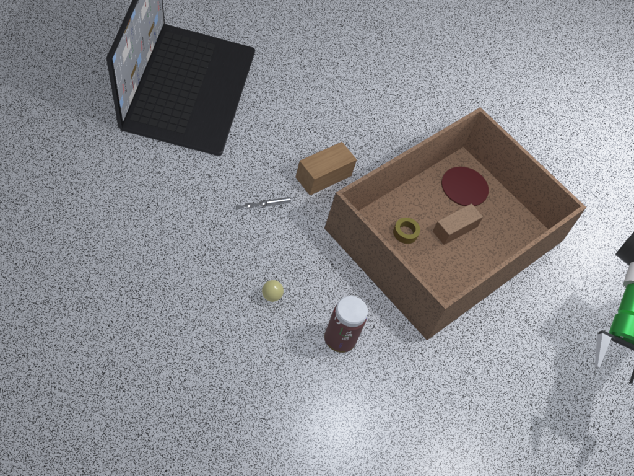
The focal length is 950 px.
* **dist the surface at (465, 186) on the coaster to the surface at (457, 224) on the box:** 0.13 m
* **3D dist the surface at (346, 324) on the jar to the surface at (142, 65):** 0.73 m
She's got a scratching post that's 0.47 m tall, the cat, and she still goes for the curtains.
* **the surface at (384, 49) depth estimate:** 2.17 m
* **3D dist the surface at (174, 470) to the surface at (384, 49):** 1.09 m
